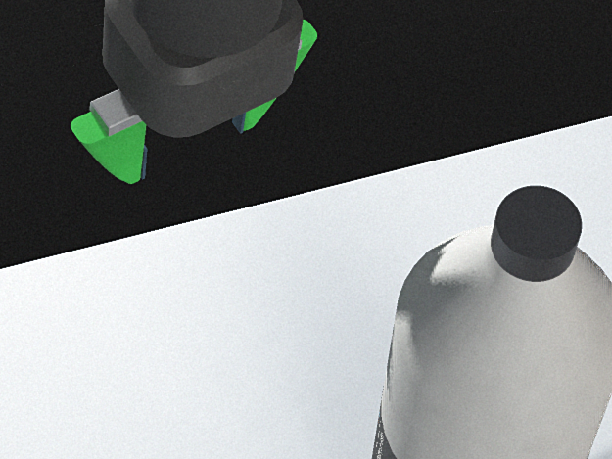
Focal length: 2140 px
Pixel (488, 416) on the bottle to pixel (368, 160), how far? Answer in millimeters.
787
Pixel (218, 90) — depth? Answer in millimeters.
771
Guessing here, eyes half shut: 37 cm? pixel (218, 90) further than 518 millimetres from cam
yep
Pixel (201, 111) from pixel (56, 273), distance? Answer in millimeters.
327
